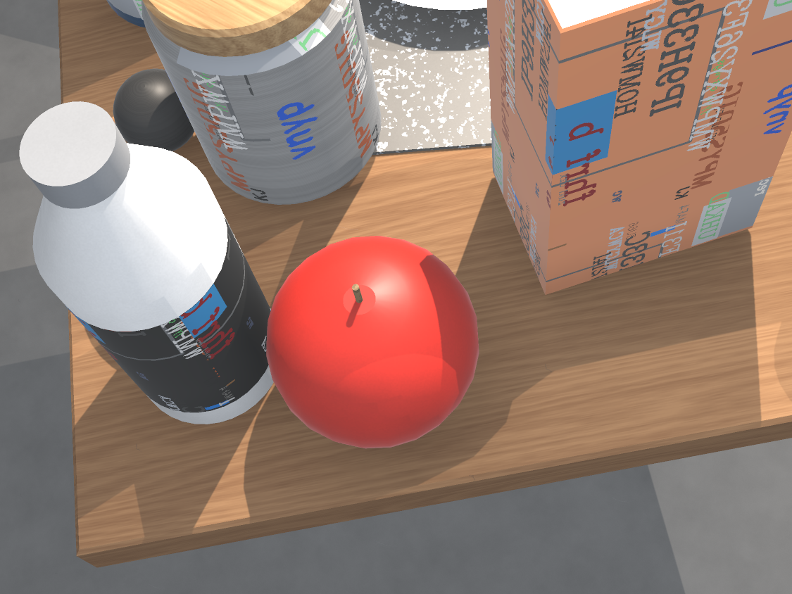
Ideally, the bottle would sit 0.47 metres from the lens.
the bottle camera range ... 0.336 metres
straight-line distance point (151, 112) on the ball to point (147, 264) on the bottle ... 0.16 metres
